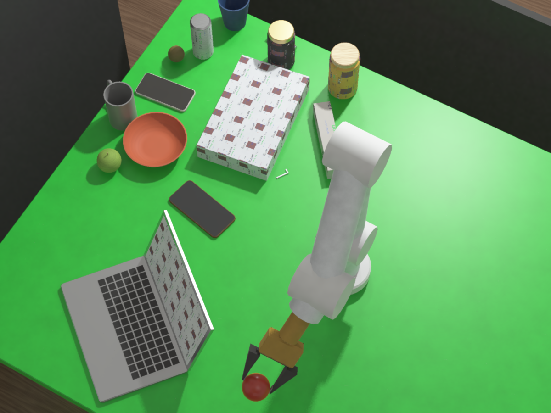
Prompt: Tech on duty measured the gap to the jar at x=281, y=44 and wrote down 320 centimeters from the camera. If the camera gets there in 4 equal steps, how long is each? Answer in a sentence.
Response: That would be 80 centimeters.

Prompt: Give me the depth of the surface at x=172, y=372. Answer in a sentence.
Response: The z-distance from the camera to the surface at x=172, y=372 is 291 centimeters.

